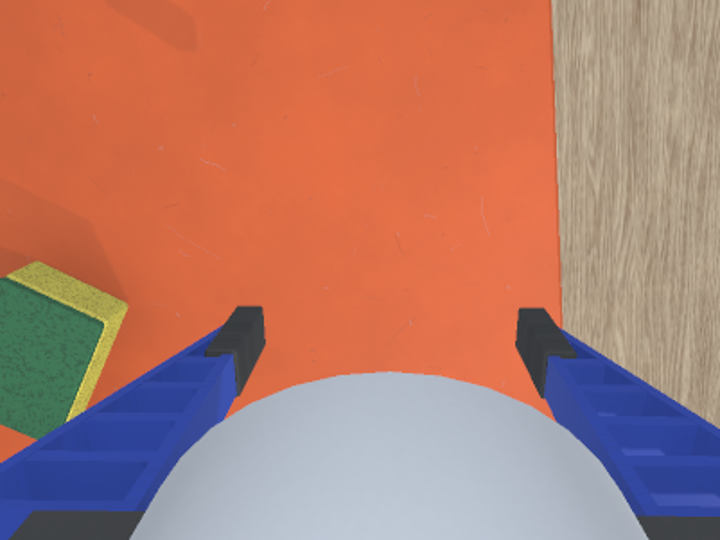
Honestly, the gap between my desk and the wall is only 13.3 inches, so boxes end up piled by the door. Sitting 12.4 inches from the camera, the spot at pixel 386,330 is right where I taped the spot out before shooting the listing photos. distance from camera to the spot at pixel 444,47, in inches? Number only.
10.1
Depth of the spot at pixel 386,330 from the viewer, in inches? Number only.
12.4
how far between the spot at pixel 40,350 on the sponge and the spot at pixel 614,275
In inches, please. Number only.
45.4
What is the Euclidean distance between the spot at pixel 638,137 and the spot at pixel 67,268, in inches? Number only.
43.1
